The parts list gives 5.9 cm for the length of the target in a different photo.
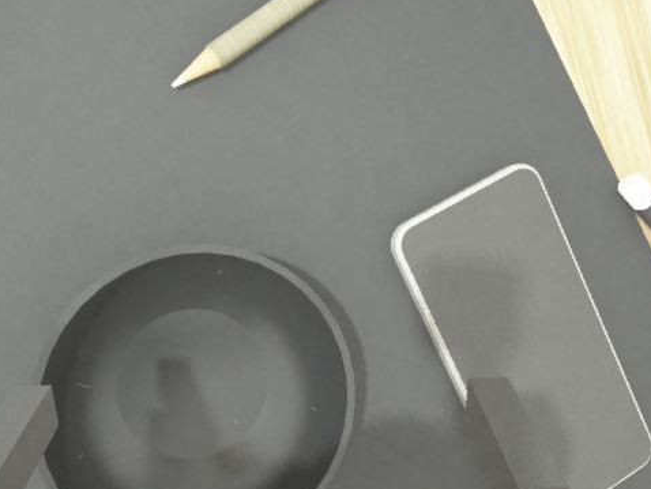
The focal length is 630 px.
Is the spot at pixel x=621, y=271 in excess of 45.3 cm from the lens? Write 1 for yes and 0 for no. 0
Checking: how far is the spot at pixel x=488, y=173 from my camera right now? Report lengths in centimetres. It's about 29 cm away.
